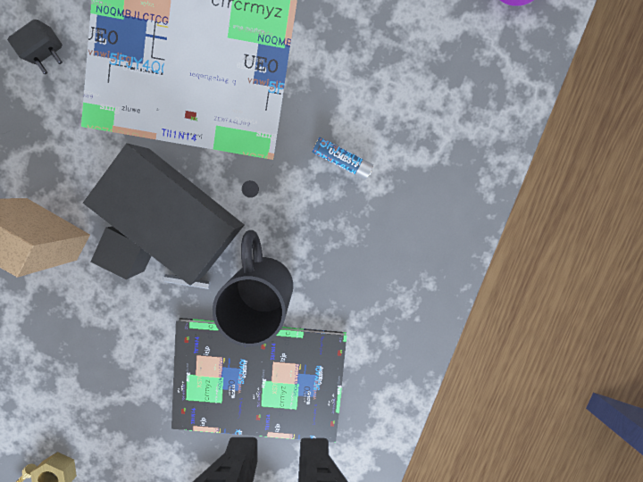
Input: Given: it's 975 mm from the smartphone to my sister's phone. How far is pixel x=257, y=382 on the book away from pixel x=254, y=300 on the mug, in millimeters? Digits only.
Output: 96
